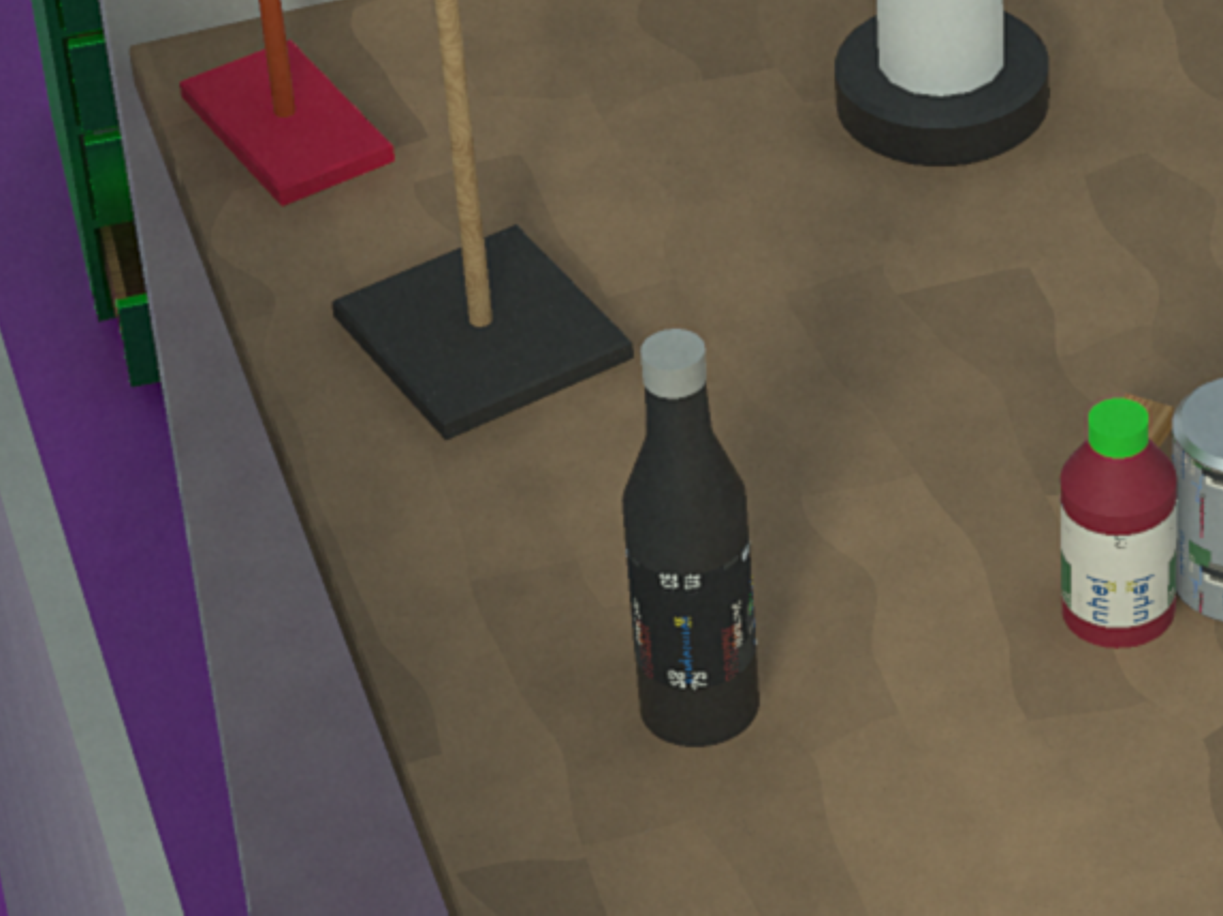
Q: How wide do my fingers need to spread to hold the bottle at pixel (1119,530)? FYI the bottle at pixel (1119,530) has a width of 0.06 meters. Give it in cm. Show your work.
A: Real span ≈ 6.0 cm, as given
Answer: 6.0 cm
